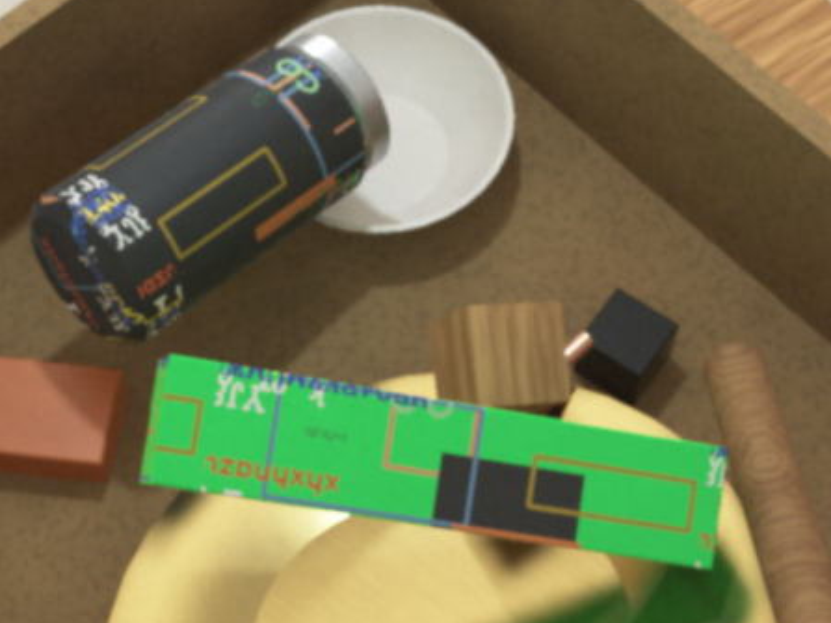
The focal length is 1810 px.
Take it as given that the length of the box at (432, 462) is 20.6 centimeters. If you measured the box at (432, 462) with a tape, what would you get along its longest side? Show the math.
Physical span ≈ 20.6 cm (as stated)
No estimate is needed, so the answer is 20.6 cm.
